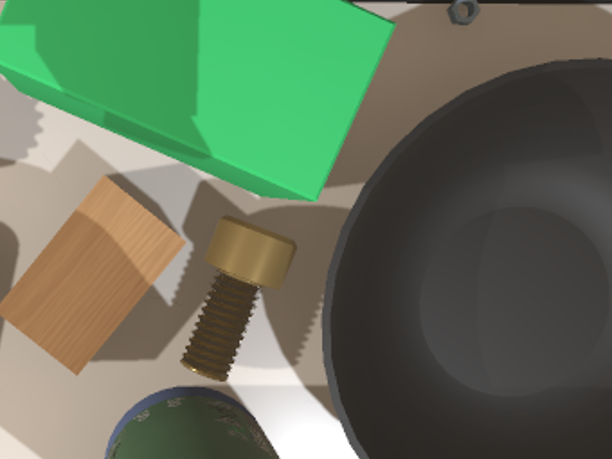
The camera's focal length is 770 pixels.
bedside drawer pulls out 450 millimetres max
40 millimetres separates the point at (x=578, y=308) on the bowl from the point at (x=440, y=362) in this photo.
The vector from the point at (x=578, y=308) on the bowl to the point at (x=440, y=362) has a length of 40 millimetres.
